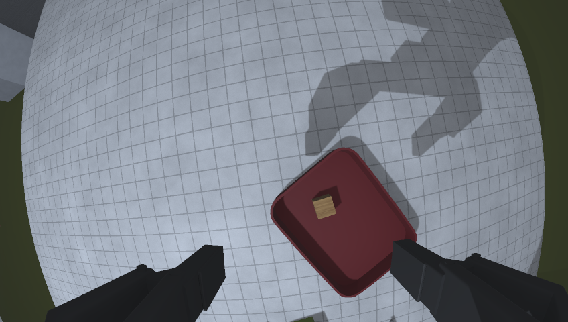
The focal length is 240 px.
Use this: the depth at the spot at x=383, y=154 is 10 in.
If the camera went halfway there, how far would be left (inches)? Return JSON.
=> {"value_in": 5}
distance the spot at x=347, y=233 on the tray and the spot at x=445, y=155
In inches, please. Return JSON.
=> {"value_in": 6.1}
